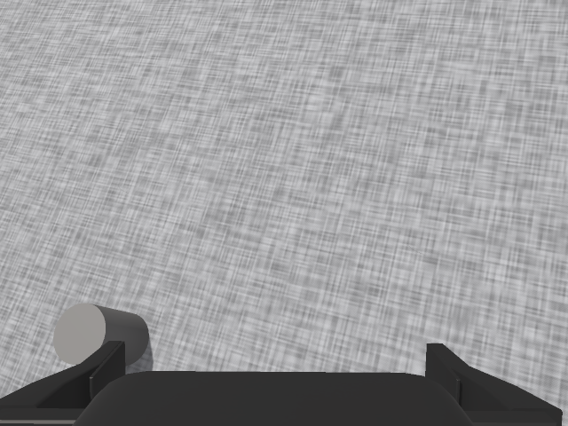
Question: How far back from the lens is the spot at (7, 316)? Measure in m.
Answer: About 0.359 meters

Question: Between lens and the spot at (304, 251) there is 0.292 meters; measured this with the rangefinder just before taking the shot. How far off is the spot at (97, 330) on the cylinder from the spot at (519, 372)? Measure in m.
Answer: About 0.231 meters

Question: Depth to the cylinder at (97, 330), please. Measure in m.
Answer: About 0.258 meters

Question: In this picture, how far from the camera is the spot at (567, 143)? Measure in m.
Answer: About 0.273 meters

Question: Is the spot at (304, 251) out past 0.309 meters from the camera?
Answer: No

